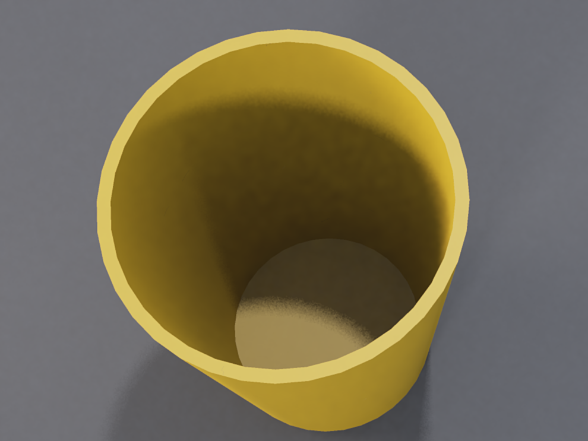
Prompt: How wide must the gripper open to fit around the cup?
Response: 3.2 inches

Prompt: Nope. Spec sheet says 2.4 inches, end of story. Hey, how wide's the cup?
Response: 2.4 inches

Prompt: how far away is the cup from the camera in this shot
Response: 13.8 inches

